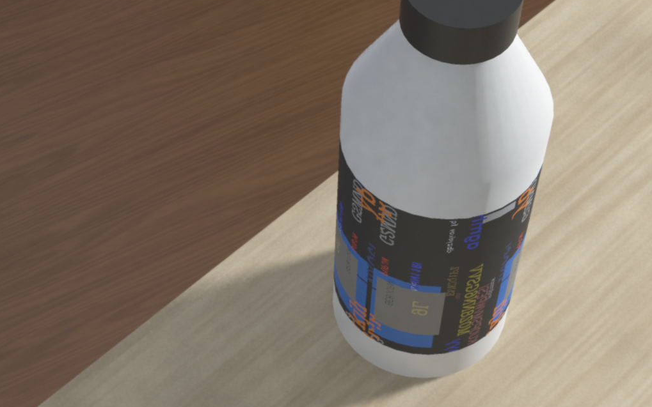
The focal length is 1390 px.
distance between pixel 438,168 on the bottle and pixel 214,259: 1.606 m.
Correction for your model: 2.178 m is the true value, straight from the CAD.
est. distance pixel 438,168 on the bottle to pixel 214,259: 2.178 m.
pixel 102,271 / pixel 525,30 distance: 1.986 m.
